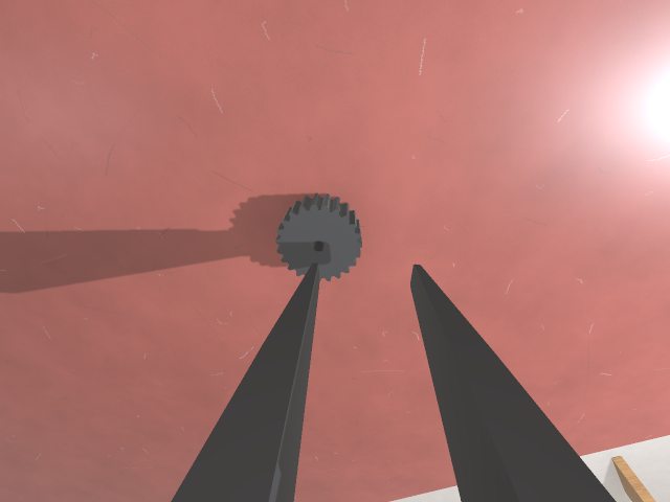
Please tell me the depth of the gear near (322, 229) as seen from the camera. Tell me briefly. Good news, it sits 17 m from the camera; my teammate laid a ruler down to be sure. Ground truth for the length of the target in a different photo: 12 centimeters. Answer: That 17 m doesn't fit this picture. I'd estimate 17.3 centimeters.
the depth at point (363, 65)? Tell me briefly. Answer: That's 15.1 centimeters.
